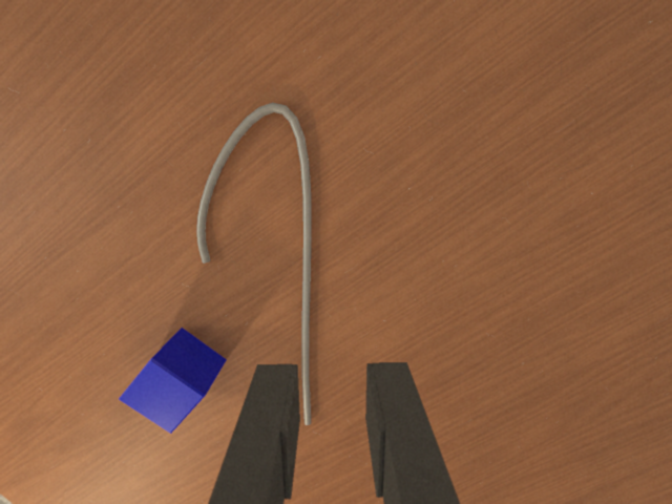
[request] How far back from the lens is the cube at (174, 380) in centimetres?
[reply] 20.7
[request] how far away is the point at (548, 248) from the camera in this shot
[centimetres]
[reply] 21.8
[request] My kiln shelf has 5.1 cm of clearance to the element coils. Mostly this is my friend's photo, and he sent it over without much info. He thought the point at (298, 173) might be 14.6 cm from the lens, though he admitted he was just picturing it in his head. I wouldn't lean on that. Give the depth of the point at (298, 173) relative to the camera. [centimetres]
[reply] 21
